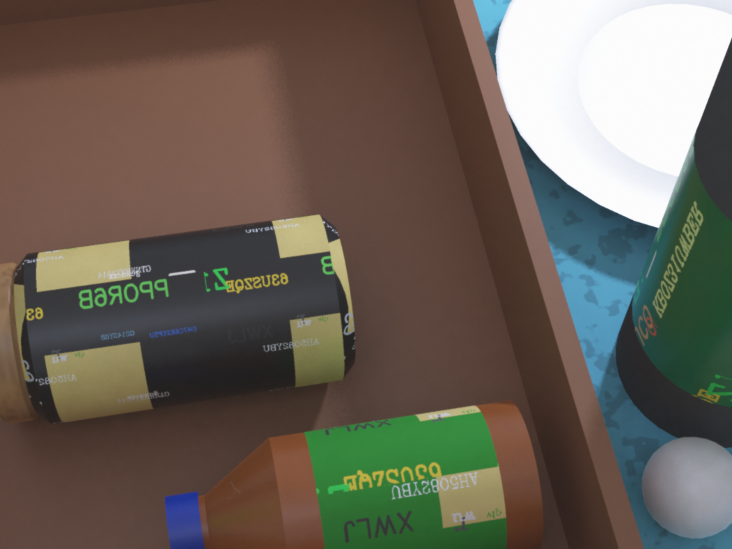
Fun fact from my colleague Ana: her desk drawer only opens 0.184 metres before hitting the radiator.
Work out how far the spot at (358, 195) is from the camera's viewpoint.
about 0.66 metres
